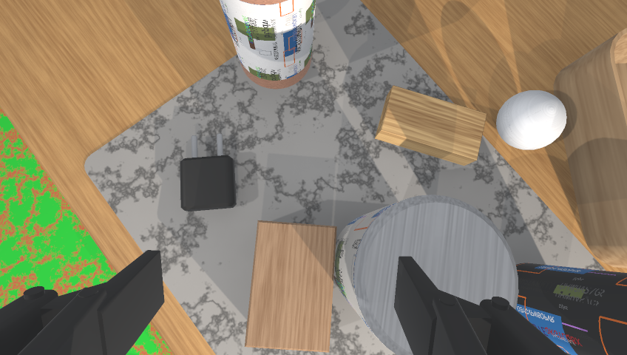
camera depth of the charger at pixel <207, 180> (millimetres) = 240
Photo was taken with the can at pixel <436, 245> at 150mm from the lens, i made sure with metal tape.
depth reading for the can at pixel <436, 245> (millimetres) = 150
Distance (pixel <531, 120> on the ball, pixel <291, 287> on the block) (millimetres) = 206
